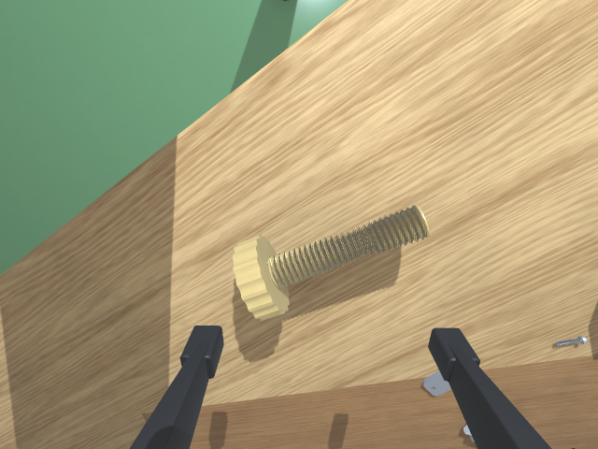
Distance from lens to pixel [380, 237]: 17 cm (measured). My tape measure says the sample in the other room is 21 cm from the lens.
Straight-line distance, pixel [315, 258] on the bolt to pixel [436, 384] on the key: 18 cm.
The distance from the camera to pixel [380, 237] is 17 cm.
